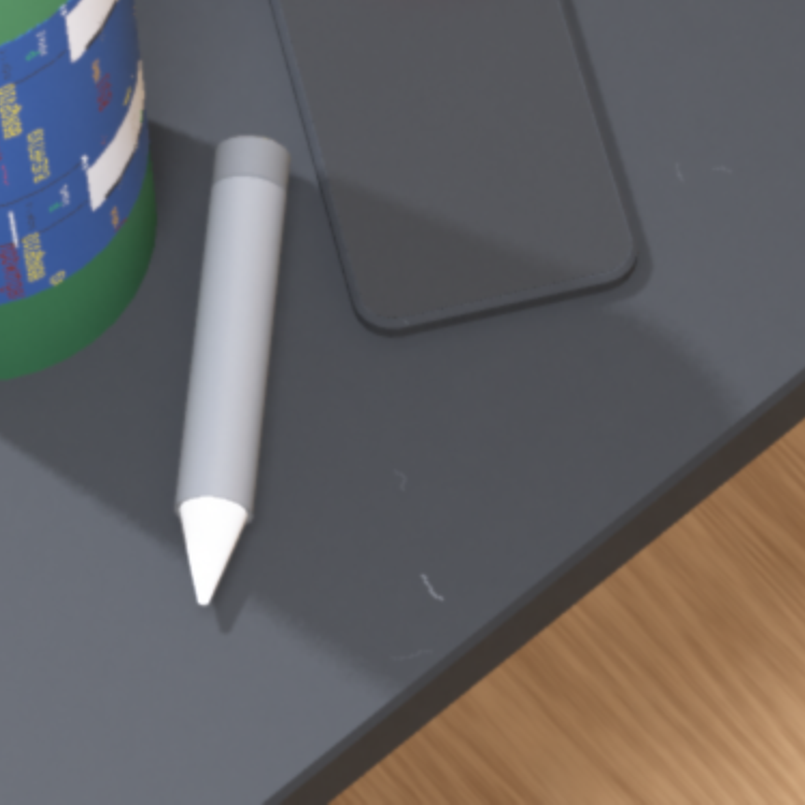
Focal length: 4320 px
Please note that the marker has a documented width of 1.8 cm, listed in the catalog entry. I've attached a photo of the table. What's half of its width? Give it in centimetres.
0.9 cm
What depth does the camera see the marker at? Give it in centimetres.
~103 cm
